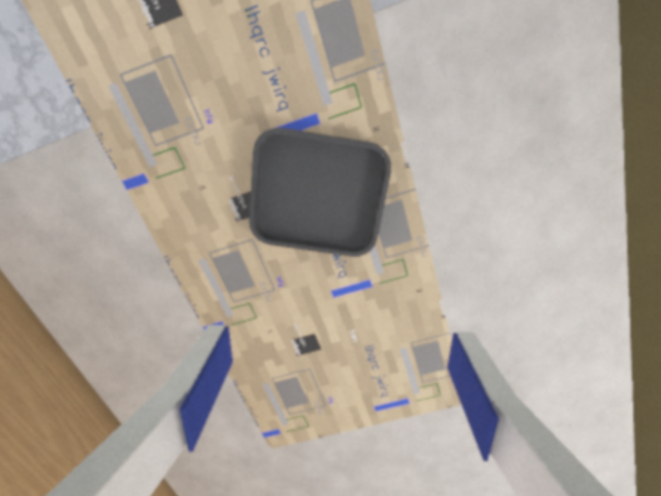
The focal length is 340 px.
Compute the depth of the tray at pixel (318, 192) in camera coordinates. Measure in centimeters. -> approximately 40.5 cm
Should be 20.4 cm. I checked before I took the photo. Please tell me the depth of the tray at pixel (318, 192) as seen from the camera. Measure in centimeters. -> 20.4 cm
